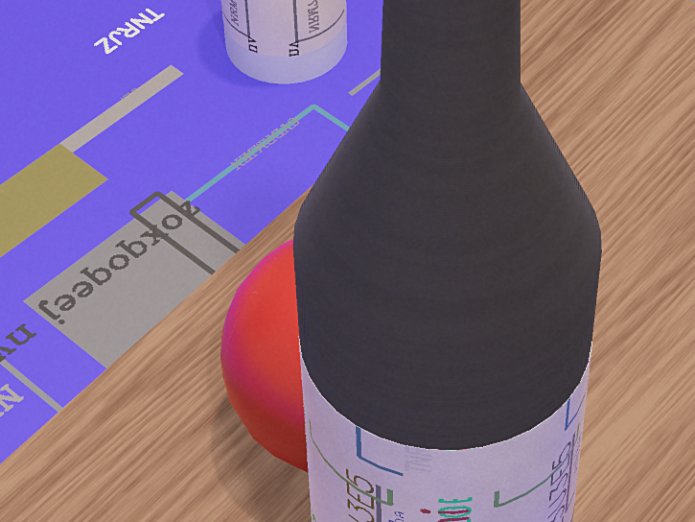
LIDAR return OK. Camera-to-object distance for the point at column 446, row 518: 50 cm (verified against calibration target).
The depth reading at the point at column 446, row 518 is 50 cm.
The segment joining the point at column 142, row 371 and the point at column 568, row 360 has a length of 24 cm.
